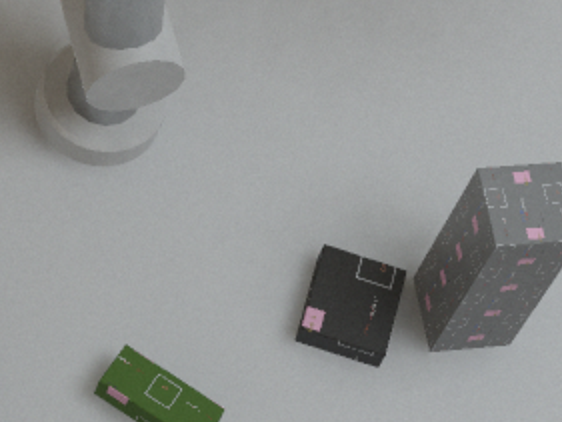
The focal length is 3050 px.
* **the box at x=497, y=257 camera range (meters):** 2.44
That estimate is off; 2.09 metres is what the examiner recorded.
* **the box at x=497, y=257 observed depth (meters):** 2.09
